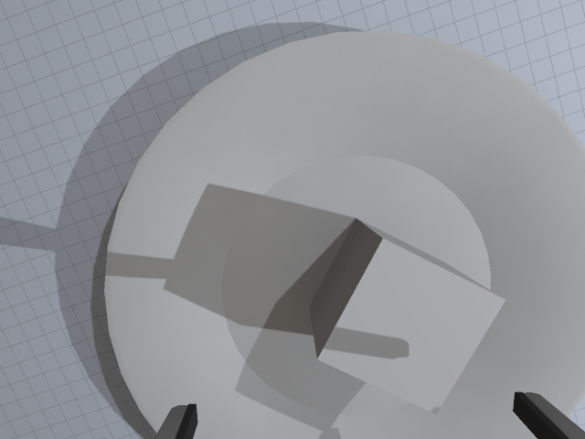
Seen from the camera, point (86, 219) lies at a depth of 7 inches.
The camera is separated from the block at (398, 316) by 5 inches.
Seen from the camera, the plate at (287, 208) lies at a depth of 7 inches.
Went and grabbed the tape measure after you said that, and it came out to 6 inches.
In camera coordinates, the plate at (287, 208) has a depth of 6 inches.
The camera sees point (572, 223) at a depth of 6 inches.
